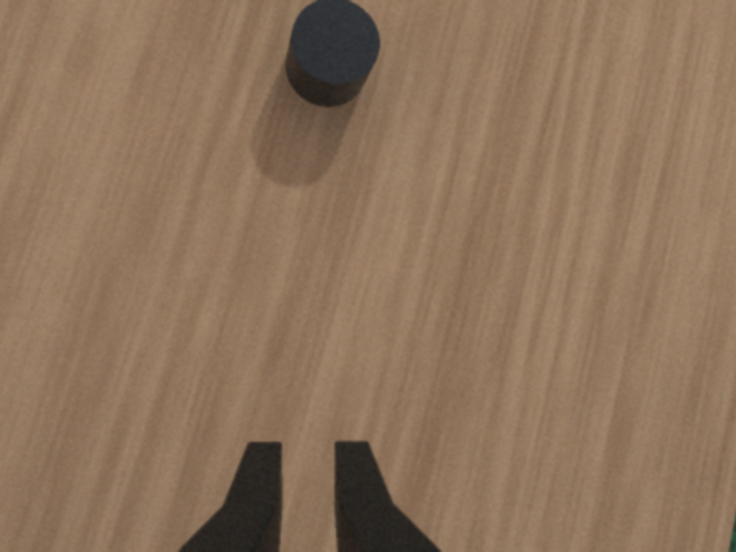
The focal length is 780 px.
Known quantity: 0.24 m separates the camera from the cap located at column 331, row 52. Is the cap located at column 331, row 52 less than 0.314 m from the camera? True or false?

True.

